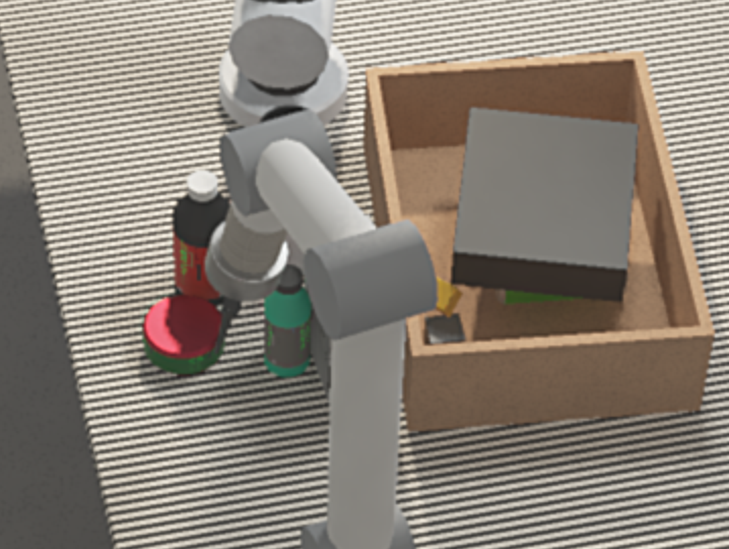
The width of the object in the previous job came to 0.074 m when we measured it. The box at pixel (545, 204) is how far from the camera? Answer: Maybe 2.9 m.
